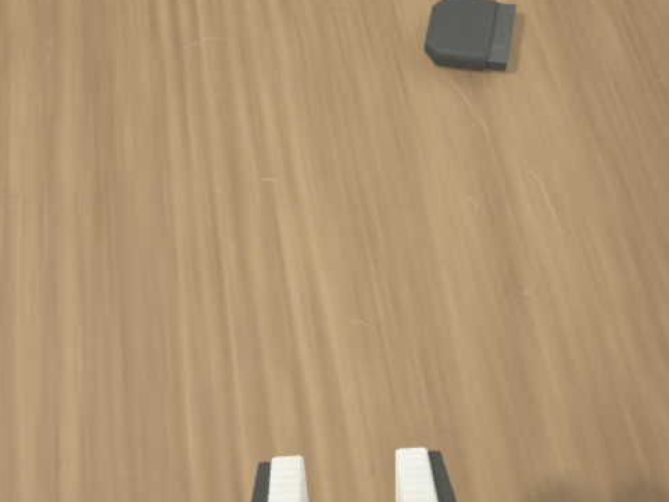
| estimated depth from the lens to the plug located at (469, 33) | 26.3 cm |
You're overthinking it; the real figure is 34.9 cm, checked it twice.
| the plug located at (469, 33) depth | 34.9 cm |
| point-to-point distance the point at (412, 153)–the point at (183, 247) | 13.5 cm |
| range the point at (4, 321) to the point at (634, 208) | 33.6 cm |
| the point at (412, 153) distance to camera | 34.1 cm |
